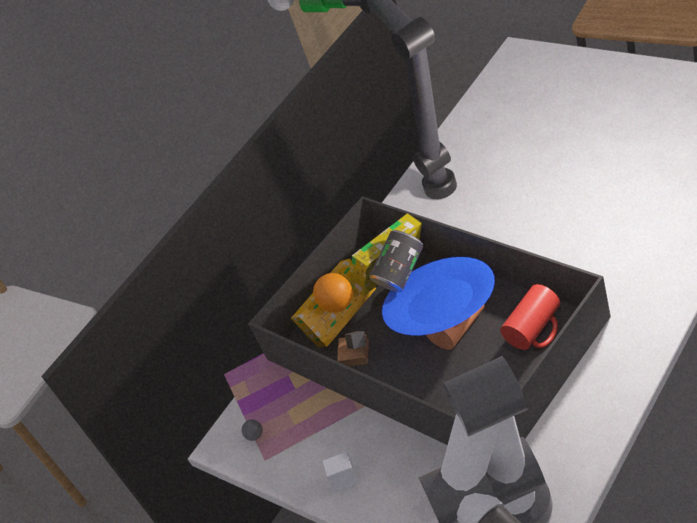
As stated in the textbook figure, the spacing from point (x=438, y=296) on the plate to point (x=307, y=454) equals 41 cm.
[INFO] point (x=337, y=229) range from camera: 243 cm.
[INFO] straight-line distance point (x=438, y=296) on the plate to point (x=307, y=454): 41 cm.
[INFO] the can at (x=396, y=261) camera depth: 225 cm.
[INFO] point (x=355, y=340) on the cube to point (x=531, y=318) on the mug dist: 36 cm.
